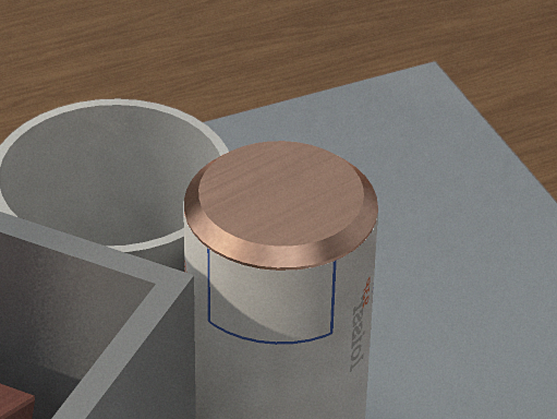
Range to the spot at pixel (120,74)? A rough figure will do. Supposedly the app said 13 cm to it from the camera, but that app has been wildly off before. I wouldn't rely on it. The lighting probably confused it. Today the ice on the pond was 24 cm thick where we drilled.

Approximately 198 cm

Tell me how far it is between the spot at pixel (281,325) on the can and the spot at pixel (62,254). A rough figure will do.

Approximately 6 cm

